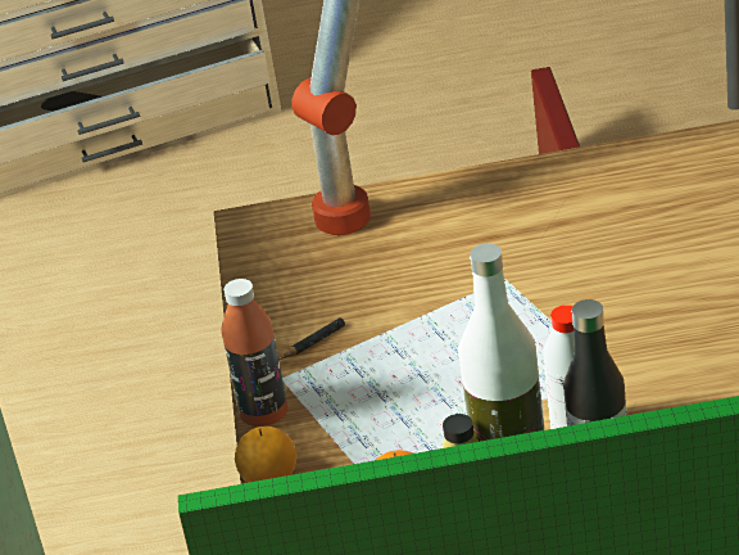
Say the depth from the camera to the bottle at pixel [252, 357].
2.2 m

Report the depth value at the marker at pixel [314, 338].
2.35 m

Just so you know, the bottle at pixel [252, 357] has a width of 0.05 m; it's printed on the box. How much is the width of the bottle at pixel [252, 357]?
0.05 m

